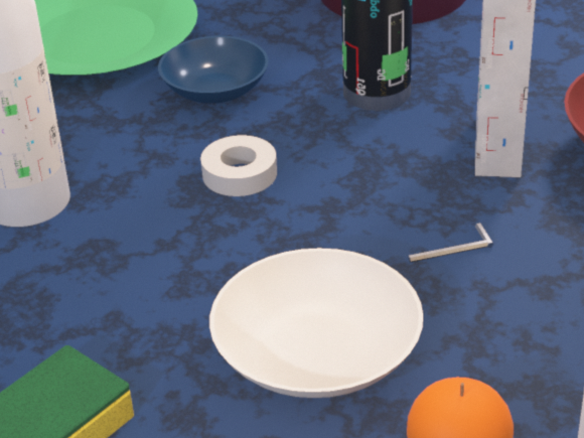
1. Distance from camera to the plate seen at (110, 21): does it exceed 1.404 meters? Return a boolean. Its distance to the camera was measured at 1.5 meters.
True
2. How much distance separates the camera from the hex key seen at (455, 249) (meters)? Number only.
1.137
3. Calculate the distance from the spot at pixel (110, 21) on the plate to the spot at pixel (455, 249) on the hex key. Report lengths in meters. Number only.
0.573
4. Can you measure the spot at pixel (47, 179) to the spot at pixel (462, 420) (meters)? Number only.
0.486
